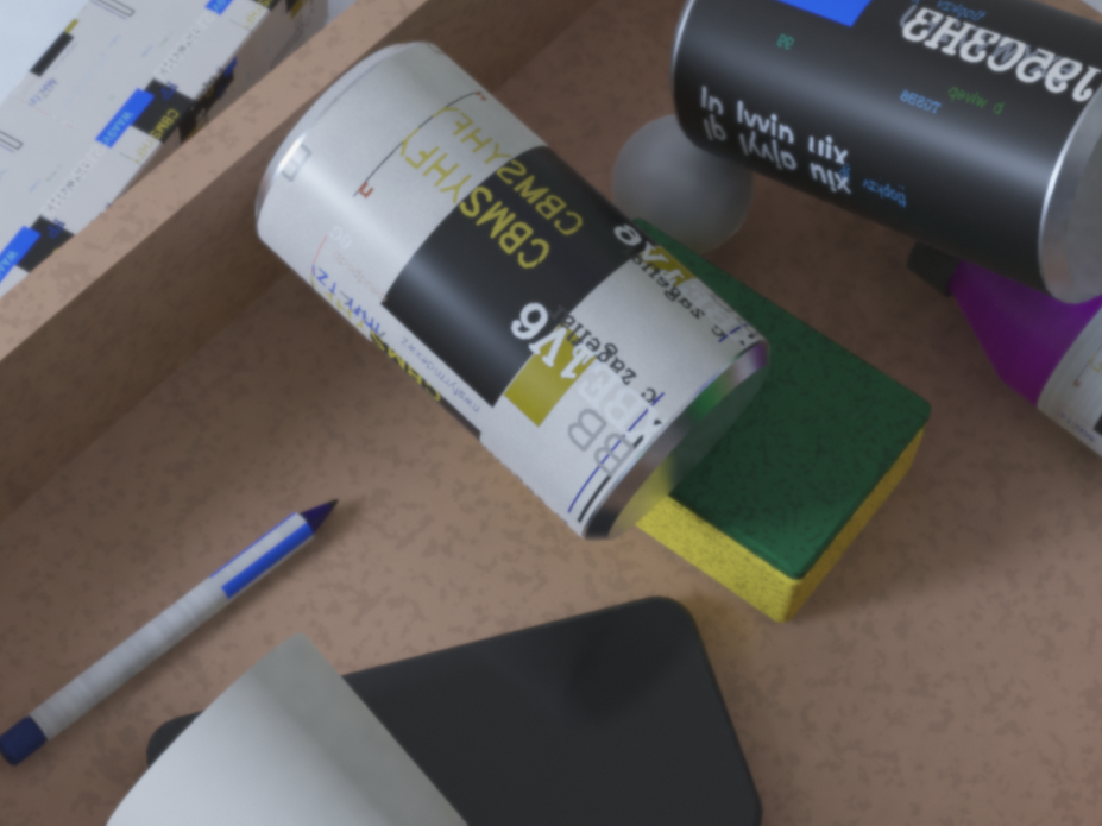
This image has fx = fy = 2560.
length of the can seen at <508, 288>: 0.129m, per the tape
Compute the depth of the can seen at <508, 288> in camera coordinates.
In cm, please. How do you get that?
Real span ~ 12.9 cm (from the question)
Edges: (314, 105), (698, 461)
Span in pixels = sqrt((698 - 314)**2 + (461 - 105)**2) = 524 px
Depth = focal length * real span / span in pixels = 2560 * 12.9 / 524 = 63.0 cm
